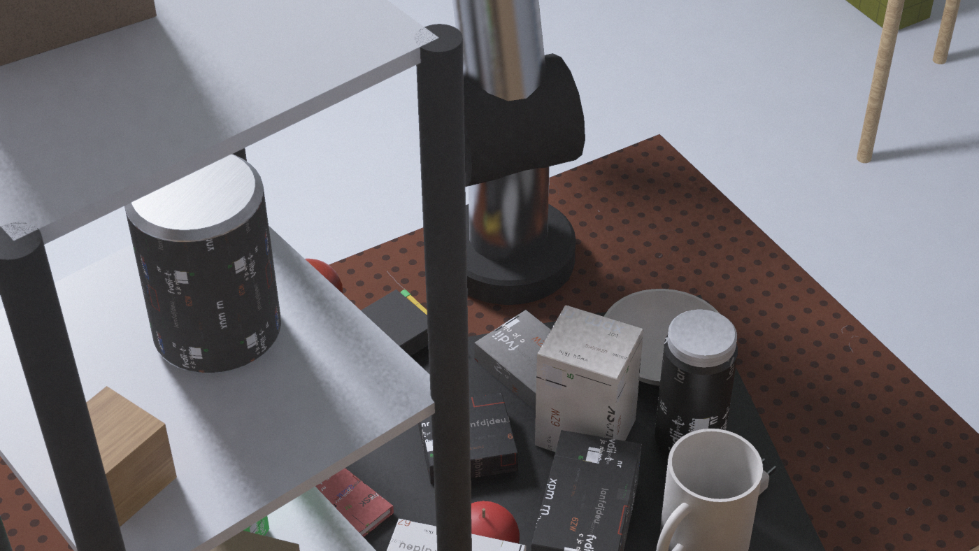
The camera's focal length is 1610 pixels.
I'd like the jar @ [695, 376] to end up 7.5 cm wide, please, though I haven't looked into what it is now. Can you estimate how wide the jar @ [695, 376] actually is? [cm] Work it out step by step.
Depth ≈ 142.9 cm
Endpoints: (660, 380), (732, 387)
Size in the image = √((732 - 660)² + (387 - 380)²) = 72 px
Physical size = depth · size in the image / focal length = 142.9 · 72 / 1610 = 6.4 cm
